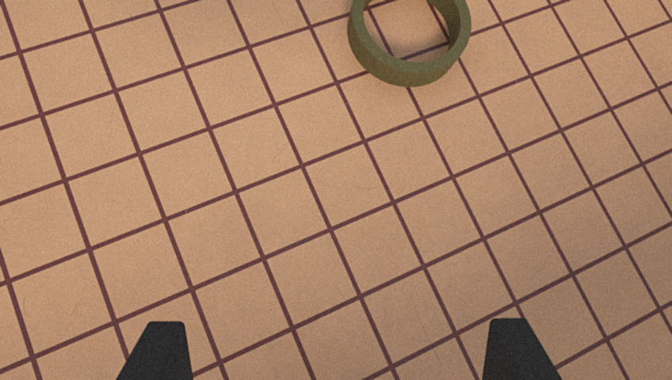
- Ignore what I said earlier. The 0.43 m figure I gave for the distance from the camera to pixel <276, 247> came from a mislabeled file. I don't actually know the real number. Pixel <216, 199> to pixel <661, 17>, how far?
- Straight line: 0.414 m.
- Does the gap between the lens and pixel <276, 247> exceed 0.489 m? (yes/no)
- No.
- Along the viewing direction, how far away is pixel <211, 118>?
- 0.345 m.
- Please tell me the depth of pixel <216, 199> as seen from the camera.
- Pixel <216, 199> sits about 0.331 m away.
